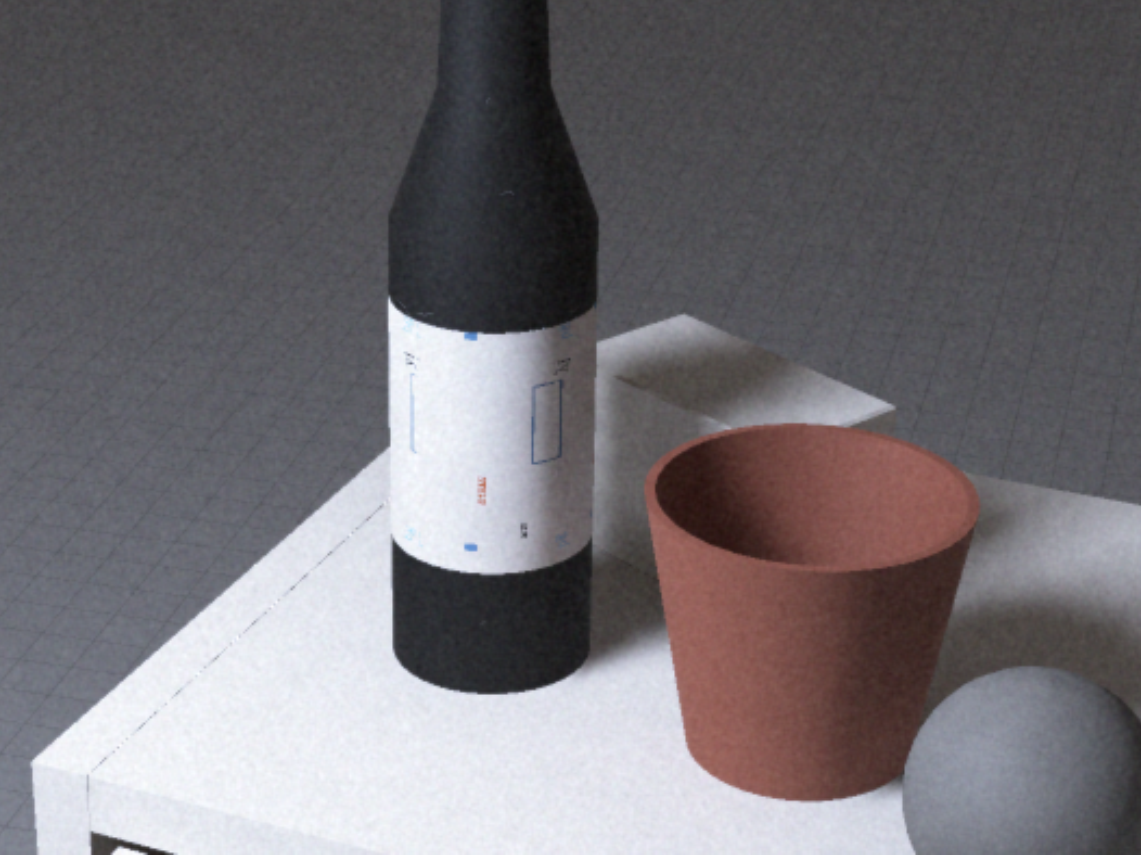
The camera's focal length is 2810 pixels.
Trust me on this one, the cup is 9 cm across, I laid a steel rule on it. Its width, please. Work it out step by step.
Real size ≈ 9.0 cm (as stated)
No estimate is needed, so the answer is 9.0 cm.
